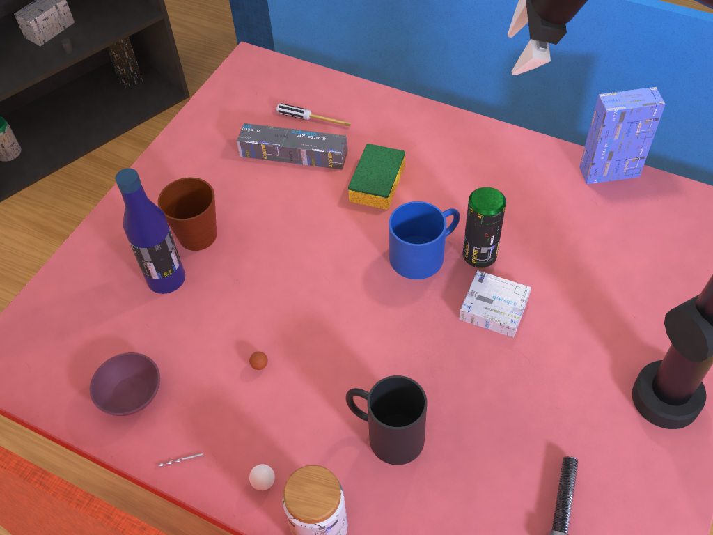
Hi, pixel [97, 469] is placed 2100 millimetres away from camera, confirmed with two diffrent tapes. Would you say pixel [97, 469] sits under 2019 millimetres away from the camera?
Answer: no
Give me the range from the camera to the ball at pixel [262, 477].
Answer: 1162 millimetres
